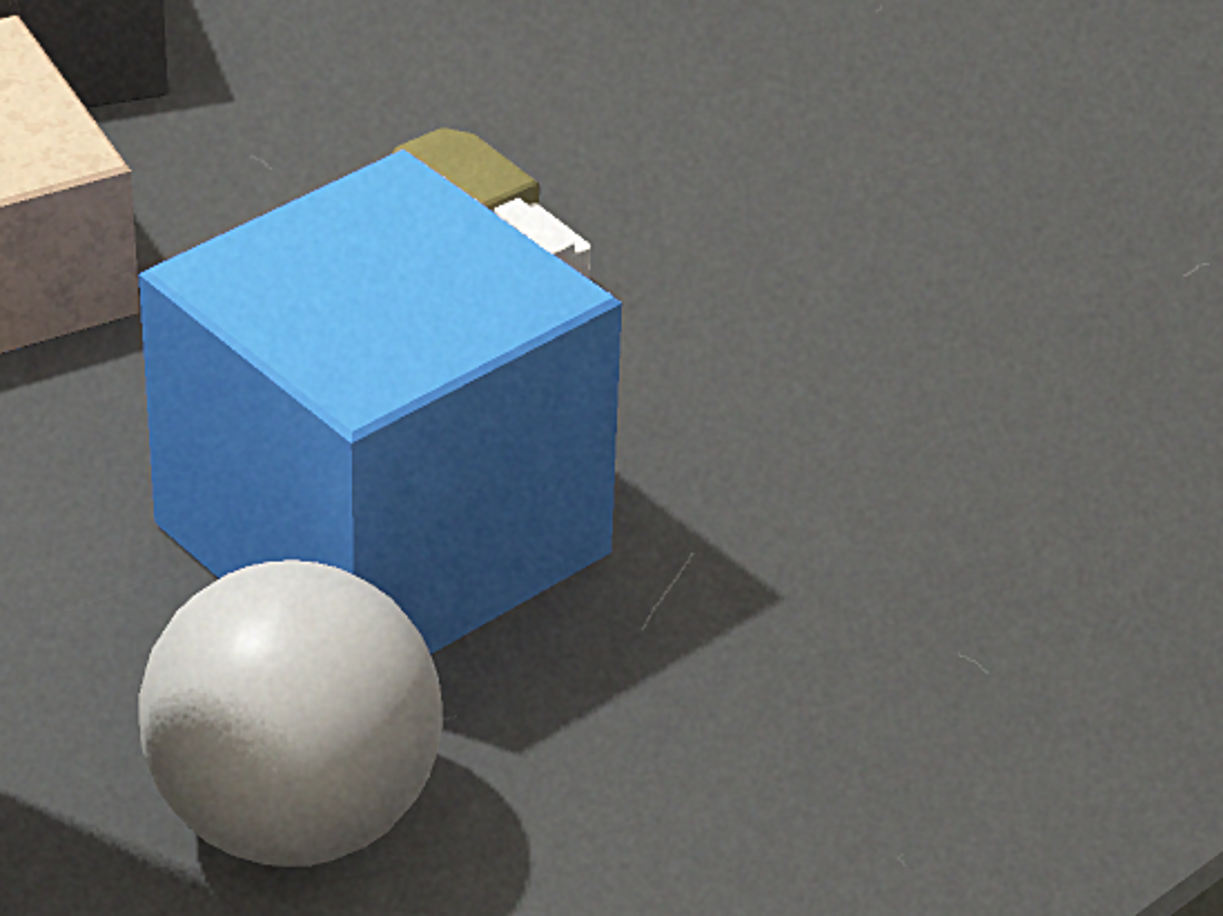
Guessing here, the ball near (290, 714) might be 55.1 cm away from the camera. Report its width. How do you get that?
Depth ≈ 45.3 cm
Edge pixels: (141, 714), (439, 714)
Size in pixels = 439 - 141 = 298 px
Focal length ≈ 3520 px
Actual size = depth * size in pixels / focal length = 45.3 * 298 / 3520 = 3.8 cm
